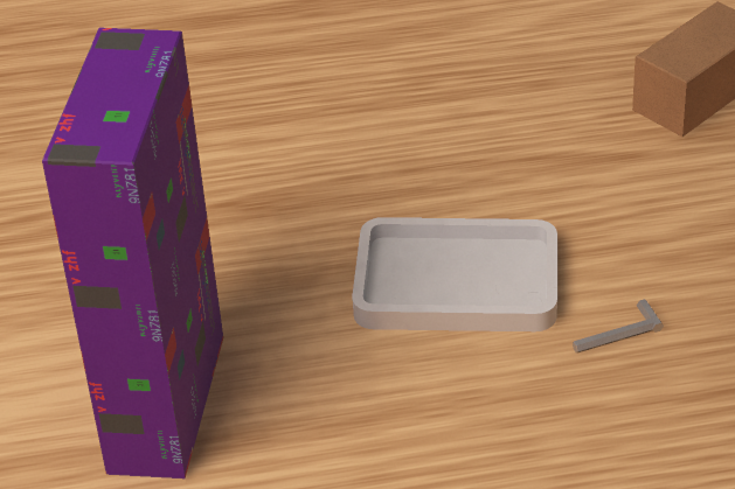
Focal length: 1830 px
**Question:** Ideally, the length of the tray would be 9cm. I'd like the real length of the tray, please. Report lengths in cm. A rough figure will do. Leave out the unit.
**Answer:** 10

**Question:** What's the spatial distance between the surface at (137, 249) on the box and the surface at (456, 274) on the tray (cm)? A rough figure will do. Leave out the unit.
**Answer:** 23

